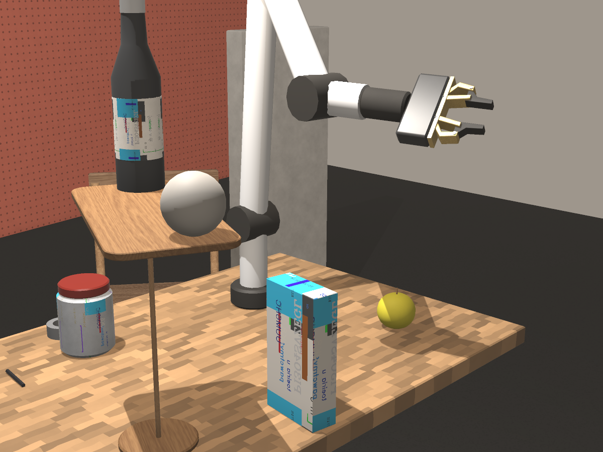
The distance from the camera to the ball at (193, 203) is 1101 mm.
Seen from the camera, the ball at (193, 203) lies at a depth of 1101 mm.
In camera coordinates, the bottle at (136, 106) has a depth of 1347 mm.
